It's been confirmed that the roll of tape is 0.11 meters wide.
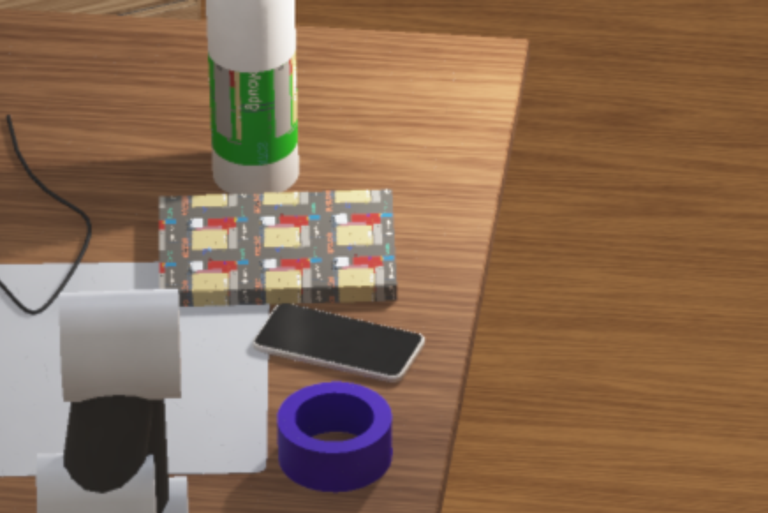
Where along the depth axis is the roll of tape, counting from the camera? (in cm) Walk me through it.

Actual span ≈ 11.0 cm (your figure)
Opposite edges: (279, 437), (391, 437)
Span in the image = 391 - 279 = 112 px
Focal length ≈ 5560 px
Depth = focal length * actual span / span in the image = 5560 * 11.0 / 112 = 546.1 cm
